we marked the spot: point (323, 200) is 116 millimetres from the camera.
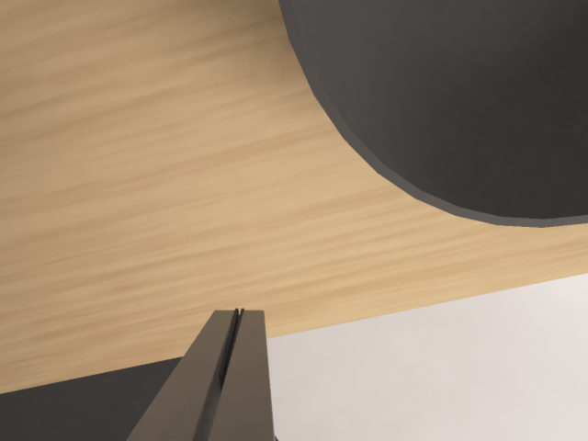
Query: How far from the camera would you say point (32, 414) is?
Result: 984 millimetres
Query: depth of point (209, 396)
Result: 56 millimetres
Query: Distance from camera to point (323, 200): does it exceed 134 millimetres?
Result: no
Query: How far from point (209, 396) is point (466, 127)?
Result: 88 millimetres
